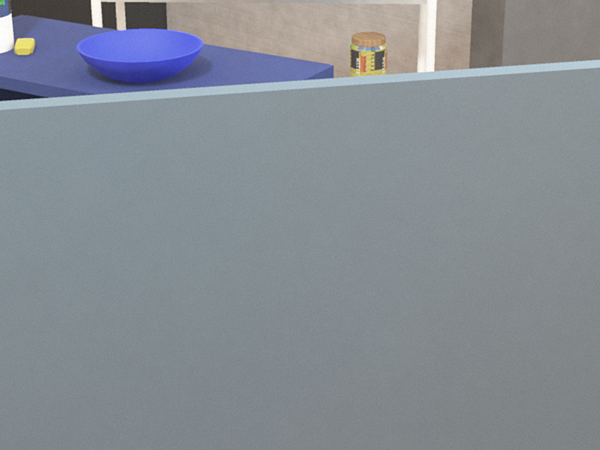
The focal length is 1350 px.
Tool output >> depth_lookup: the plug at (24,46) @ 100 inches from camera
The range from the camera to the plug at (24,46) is 100 inches.
